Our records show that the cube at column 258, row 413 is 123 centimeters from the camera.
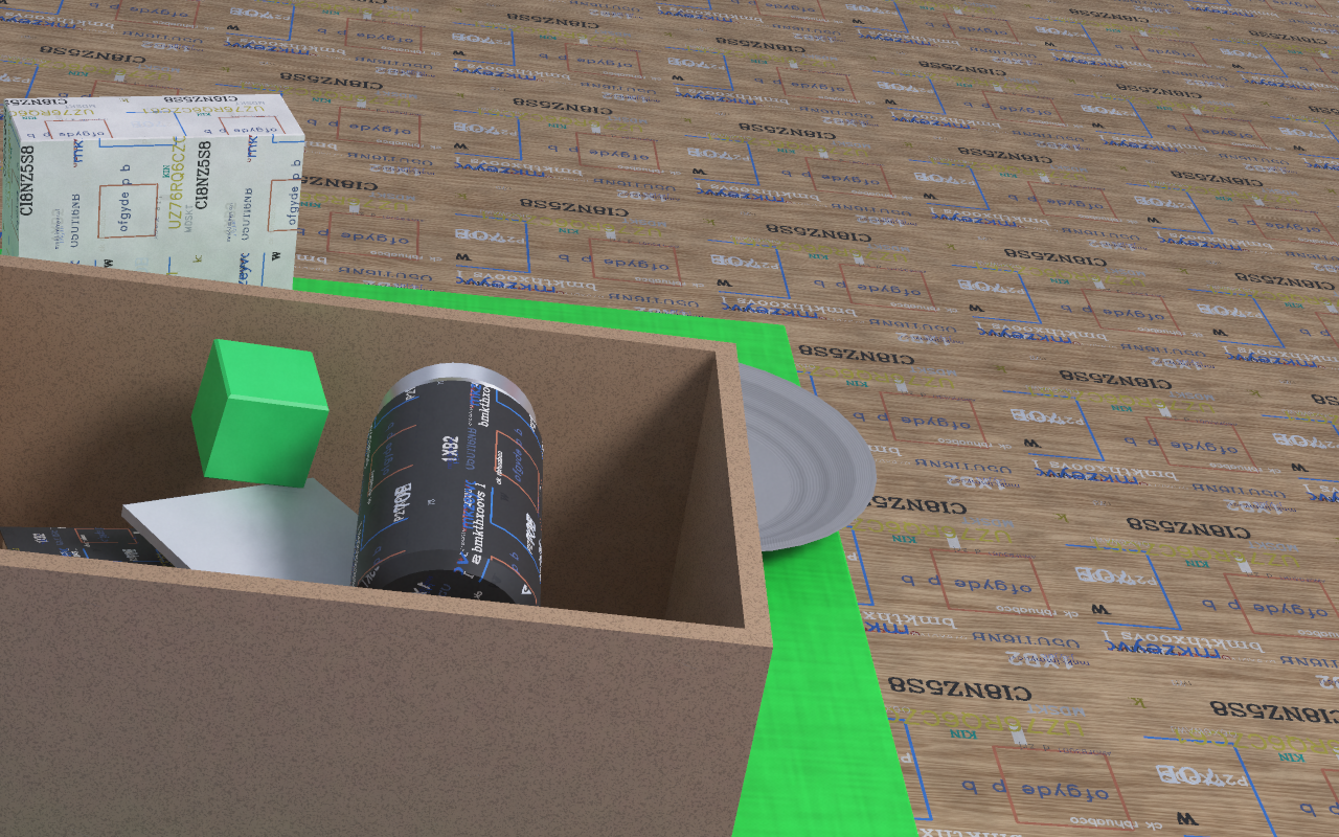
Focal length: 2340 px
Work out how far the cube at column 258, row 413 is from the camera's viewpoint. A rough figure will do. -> 123 centimeters
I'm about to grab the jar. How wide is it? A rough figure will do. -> About 9 centimeters
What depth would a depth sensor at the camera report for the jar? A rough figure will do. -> About 112 centimeters
